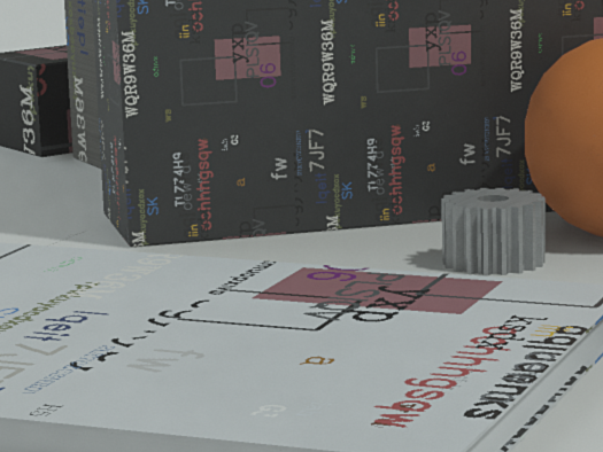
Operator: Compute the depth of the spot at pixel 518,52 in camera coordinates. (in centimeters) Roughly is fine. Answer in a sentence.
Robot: Measured from the camera, the spot at pixel 518,52 is 73 centimeters away.
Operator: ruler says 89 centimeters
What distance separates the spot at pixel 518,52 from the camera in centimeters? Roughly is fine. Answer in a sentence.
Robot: The z-distance from the camera to the spot at pixel 518,52 is 89 centimeters.
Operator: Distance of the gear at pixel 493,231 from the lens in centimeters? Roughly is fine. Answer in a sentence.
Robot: The depth at the gear at pixel 493,231 is 80 centimeters.
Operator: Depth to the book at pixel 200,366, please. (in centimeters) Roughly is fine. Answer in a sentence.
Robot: The distance between the lens and the book at pixel 200,366 is 65 centimeters.
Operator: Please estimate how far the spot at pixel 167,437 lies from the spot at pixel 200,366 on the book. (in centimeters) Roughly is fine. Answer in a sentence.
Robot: The Euclidean distance from the spot at pixel 200,366 on the book to the spot at pixel 167,437 measures 7 centimeters.
